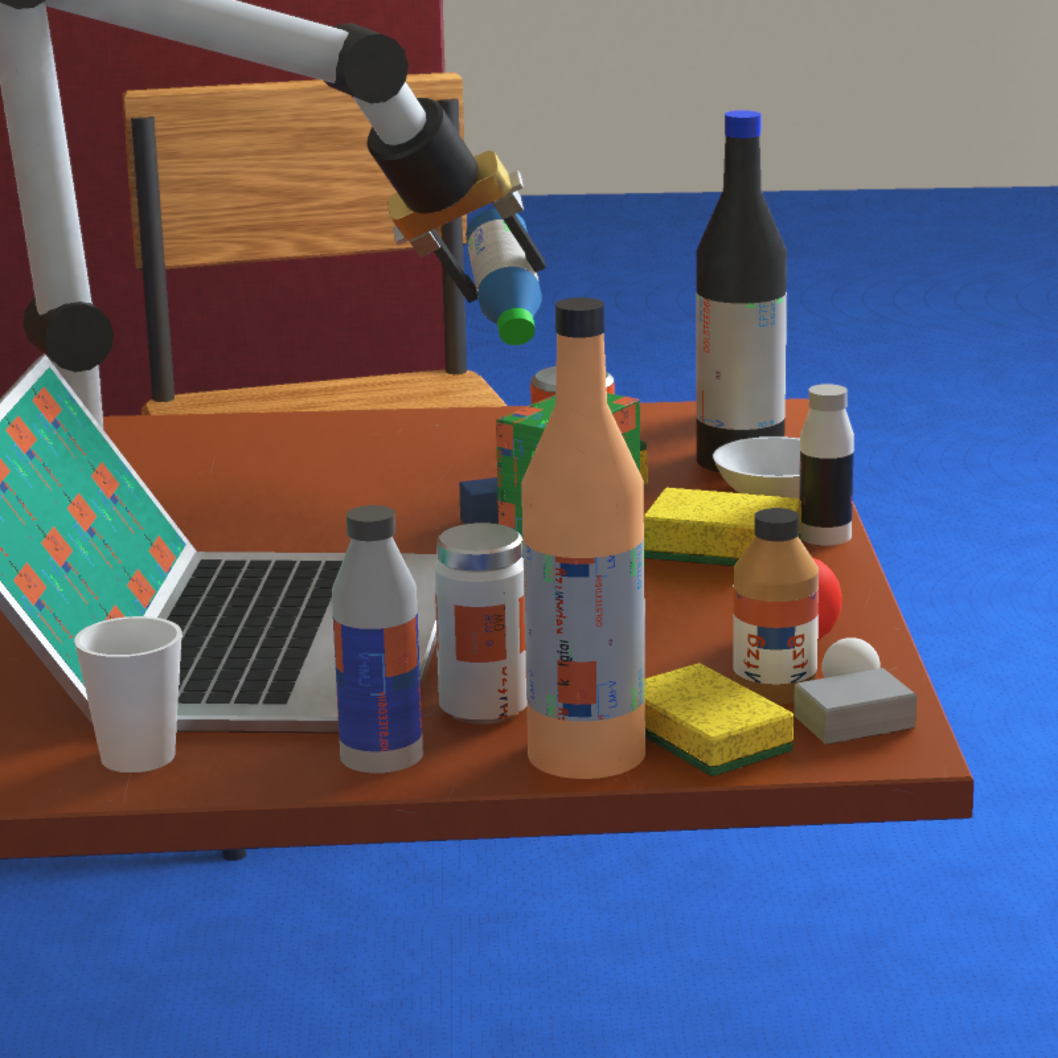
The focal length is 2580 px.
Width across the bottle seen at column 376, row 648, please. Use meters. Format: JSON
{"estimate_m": 0.05}
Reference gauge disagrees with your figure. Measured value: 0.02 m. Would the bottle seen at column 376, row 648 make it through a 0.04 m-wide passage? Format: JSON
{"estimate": true}
